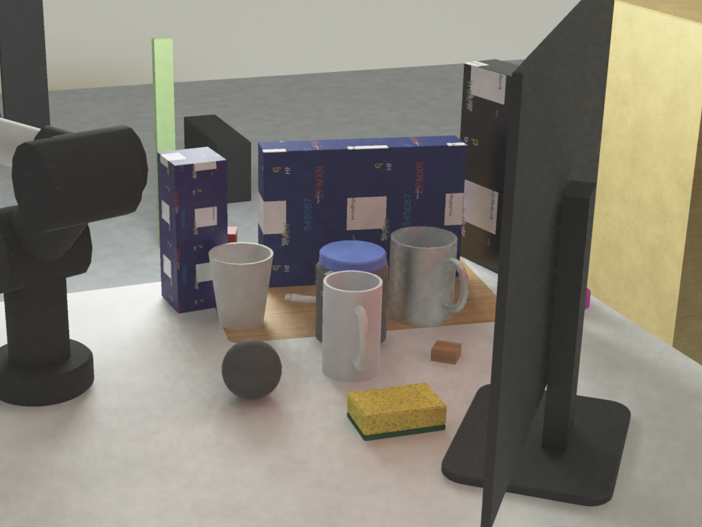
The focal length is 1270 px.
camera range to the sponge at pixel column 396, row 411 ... 1322 mm.
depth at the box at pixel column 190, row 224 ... 1592 mm.
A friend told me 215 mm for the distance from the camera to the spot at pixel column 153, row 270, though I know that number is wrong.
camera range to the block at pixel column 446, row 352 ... 1501 mm.
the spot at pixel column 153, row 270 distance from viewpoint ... 3783 mm.
